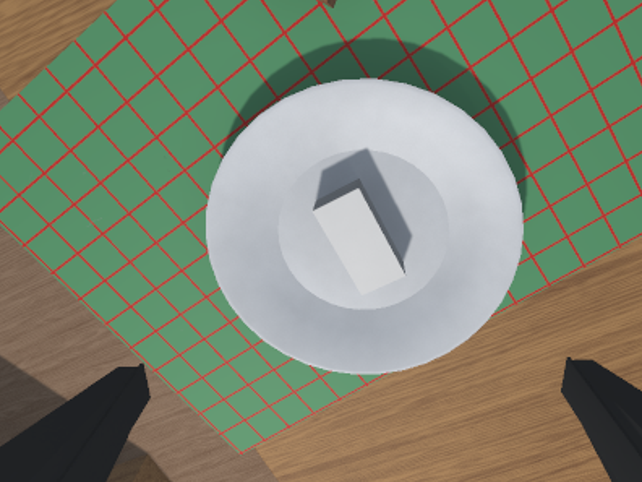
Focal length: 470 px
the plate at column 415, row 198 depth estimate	12.5 inches
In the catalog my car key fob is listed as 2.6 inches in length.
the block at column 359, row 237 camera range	12.1 inches
